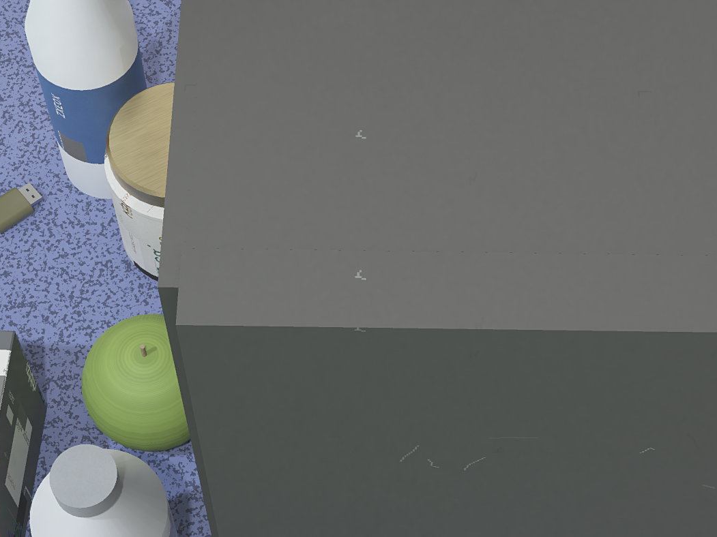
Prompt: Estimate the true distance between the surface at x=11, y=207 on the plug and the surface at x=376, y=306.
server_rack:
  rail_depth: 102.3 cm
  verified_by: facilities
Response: 68 cm

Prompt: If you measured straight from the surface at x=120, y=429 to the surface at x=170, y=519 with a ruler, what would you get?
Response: 9.3 cm

